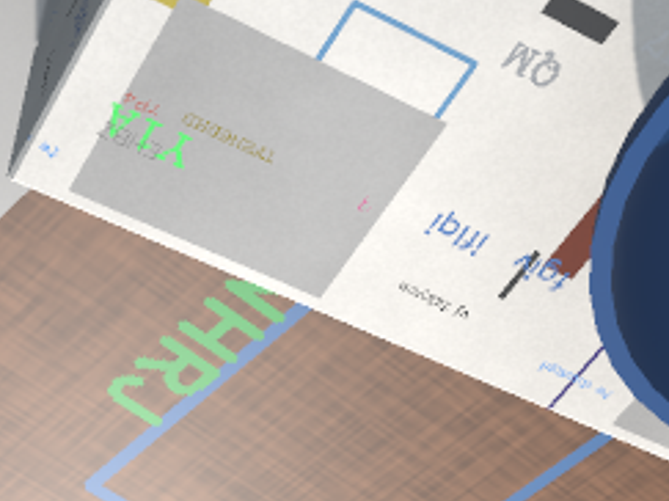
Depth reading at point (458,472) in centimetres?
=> 31.9 cm
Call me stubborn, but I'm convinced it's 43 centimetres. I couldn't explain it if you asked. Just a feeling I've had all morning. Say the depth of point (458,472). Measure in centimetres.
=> 31.9 cm
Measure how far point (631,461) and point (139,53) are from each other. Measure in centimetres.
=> 16.2 cm
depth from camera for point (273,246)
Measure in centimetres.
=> 23 cm
